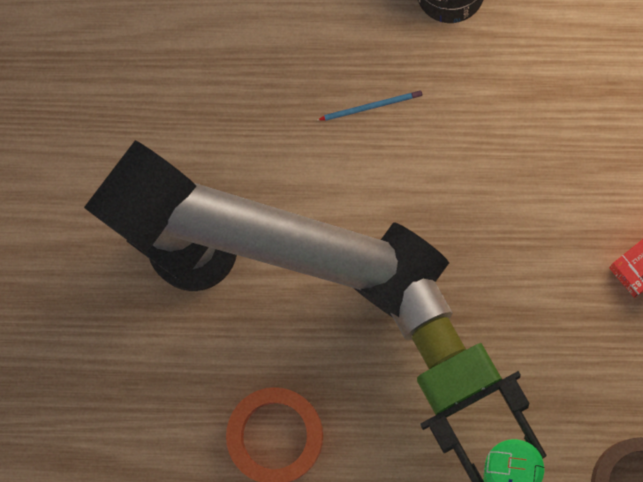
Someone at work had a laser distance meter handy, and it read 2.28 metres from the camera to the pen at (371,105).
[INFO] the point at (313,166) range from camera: 2.28 metres
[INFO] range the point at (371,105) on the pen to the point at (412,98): 0.06 metres
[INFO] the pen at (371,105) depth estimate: 2.28 metres
